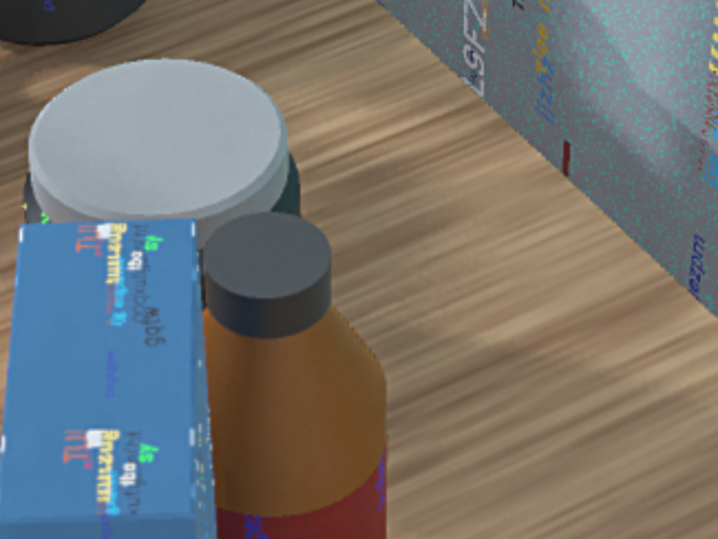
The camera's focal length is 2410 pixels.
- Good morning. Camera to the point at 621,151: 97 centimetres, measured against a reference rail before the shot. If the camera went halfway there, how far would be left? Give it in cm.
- That would be 48.5 centimetres.
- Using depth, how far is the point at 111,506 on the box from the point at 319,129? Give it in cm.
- Straight line: 38.7 centimetres.
